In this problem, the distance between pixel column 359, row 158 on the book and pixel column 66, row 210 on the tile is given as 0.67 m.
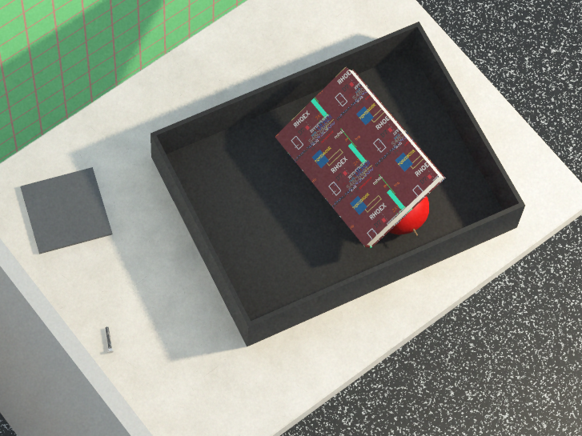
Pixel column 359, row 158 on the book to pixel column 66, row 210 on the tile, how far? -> It's 0.67 m.
